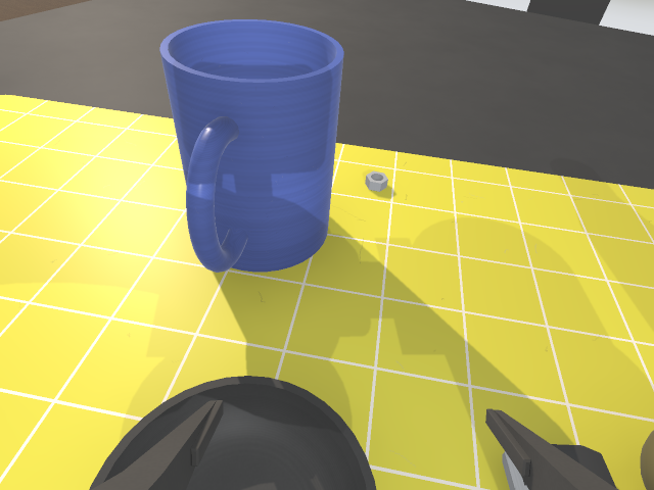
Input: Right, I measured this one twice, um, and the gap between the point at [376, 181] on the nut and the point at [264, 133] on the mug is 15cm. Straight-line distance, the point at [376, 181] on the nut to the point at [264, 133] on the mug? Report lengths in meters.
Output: 0.15 m.
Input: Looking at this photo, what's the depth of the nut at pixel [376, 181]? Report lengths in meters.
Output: 0.334 m.
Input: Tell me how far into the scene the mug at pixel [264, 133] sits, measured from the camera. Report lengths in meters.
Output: 0.201 m.
